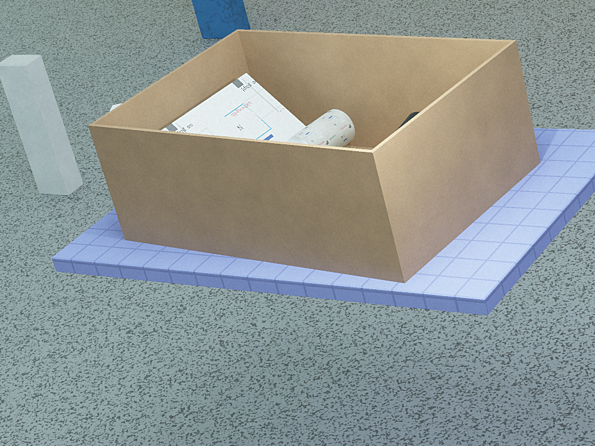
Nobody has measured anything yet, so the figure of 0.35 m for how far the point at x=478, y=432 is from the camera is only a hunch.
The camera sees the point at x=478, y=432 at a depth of 3.26 m.
